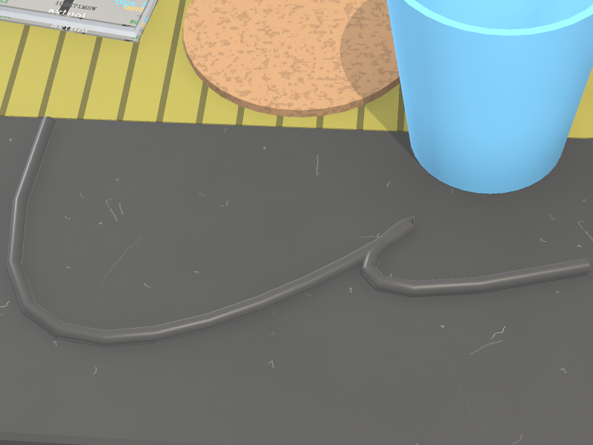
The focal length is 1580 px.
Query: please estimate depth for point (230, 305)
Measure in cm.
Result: 56.3 cm
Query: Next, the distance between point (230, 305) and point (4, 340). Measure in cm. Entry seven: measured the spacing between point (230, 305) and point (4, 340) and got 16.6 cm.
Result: 16.6 cm
